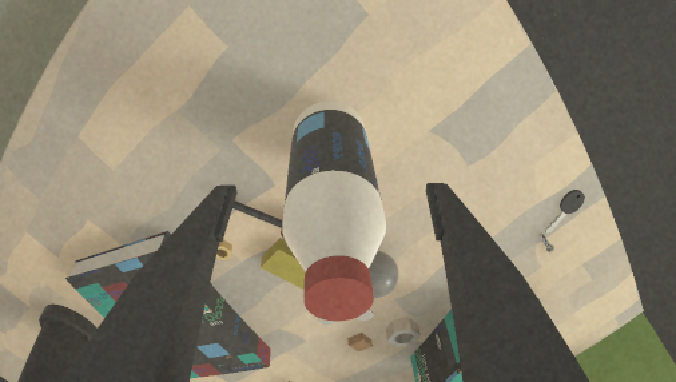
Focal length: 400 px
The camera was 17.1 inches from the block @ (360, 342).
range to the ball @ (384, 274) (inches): 13.1
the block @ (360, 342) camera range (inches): 17.1
